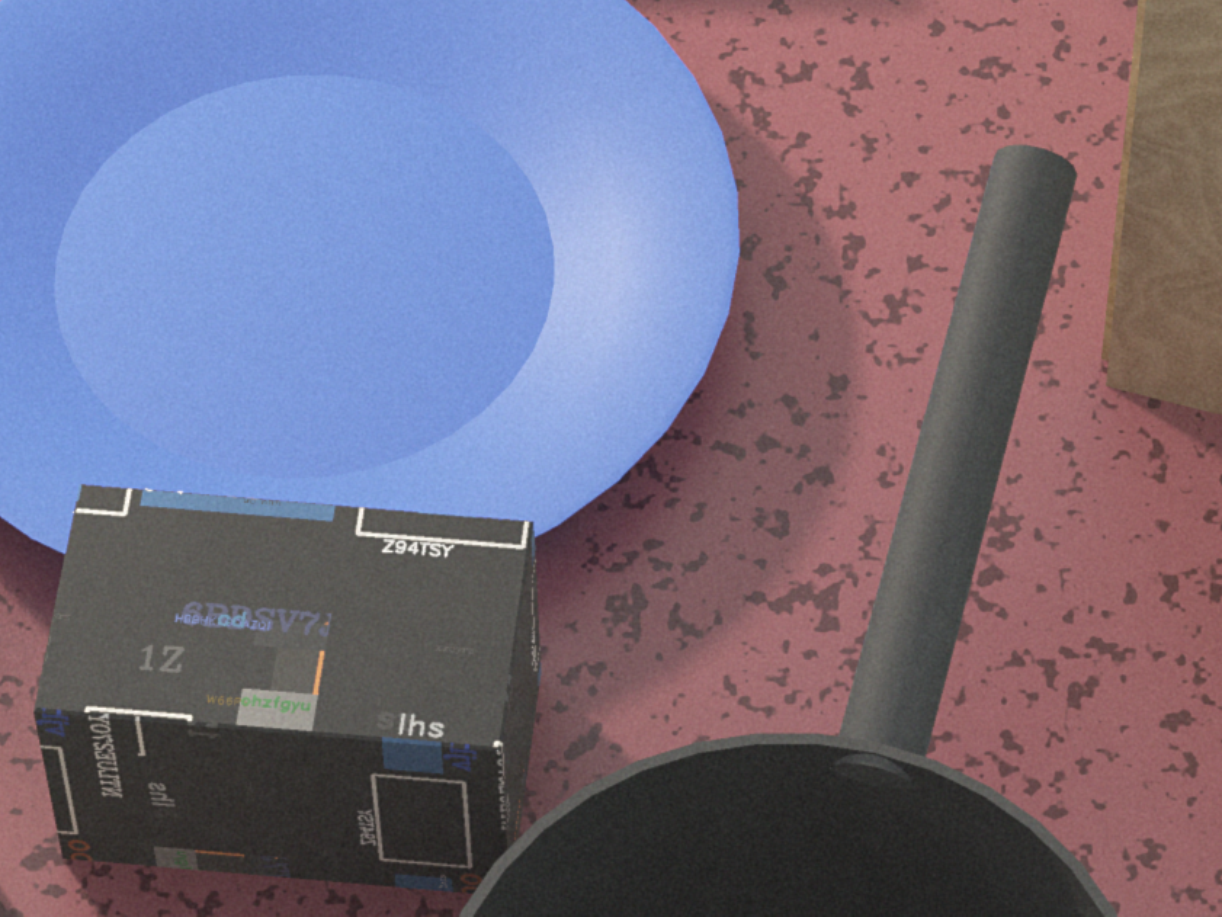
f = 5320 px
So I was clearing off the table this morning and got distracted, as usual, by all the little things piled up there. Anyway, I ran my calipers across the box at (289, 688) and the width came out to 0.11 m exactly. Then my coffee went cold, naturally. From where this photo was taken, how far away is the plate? 1.28 m
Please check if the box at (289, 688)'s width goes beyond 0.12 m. no
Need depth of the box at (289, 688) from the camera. 1.13 m
